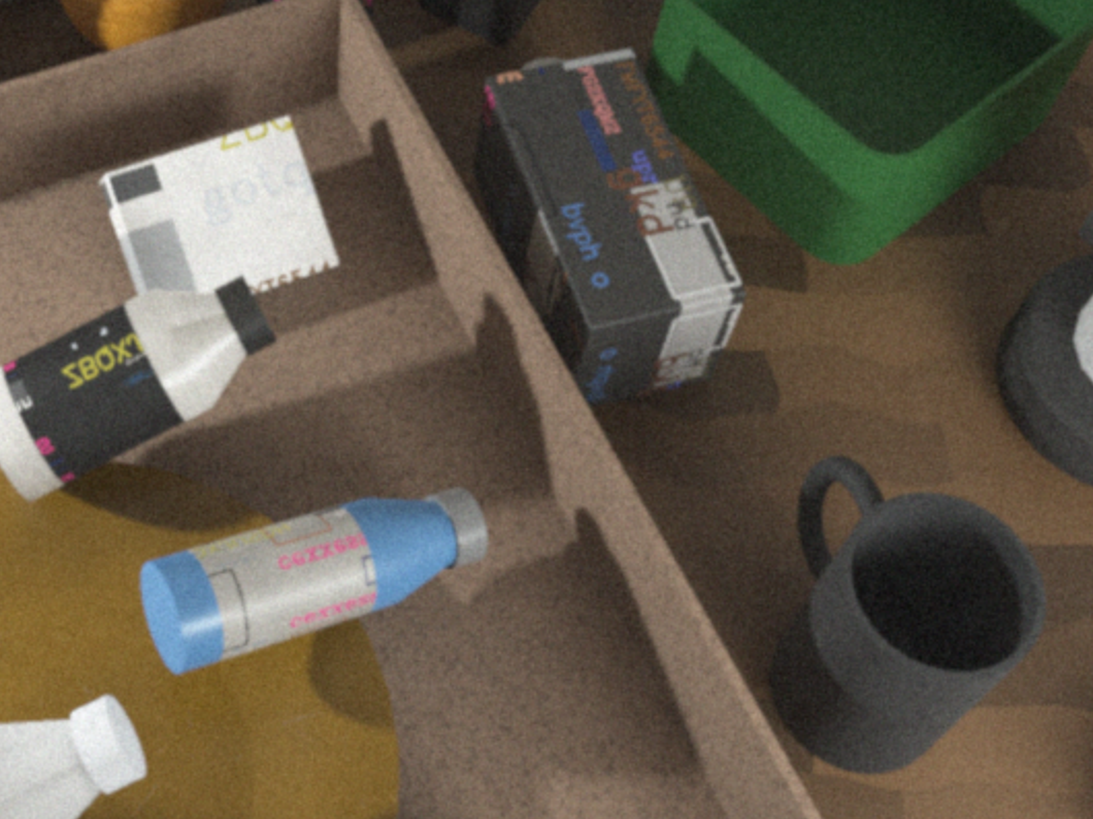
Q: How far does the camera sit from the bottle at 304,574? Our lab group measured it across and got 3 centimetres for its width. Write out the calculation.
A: Actual size ≈ 3.0 cm (given)
Endpoints: (300, 518), (331, 623)
Apparent size = √((331 − 300)² + (623 − 518)²) = 109 px
Focal length ≈ 1690 px
Depth = focal length × actual size ÷ apparent size = 1690 × 3.0 ÷ 109 = 46.5 cm
